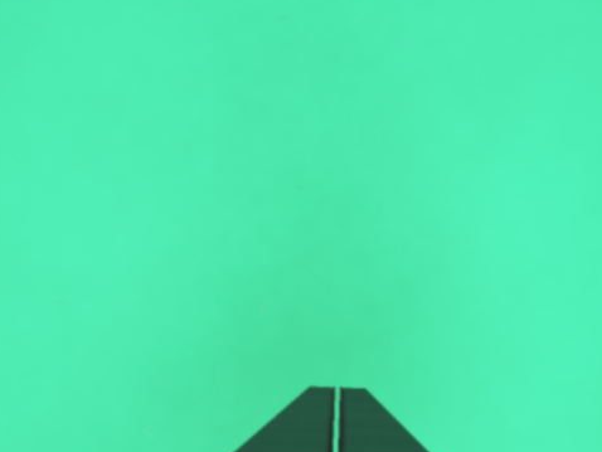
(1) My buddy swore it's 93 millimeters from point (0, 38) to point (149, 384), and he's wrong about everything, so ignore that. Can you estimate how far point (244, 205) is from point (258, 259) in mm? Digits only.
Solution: 19
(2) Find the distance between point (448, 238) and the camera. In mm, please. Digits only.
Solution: 241
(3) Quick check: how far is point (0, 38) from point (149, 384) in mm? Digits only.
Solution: 122
